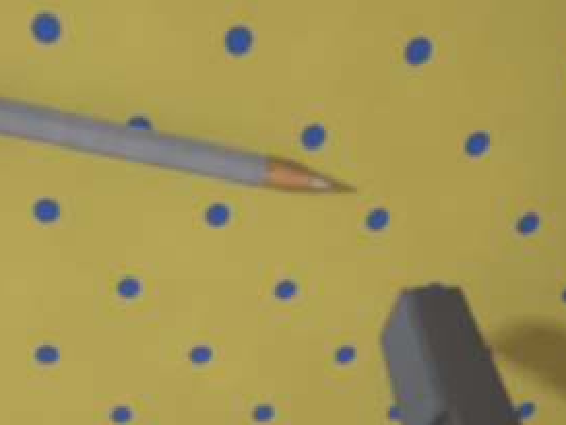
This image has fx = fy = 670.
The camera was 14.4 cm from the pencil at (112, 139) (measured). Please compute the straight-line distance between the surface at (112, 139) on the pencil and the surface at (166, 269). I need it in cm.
4 cm.
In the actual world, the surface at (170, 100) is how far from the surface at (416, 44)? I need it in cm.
5.7 cm.
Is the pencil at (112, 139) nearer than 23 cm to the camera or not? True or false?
True.
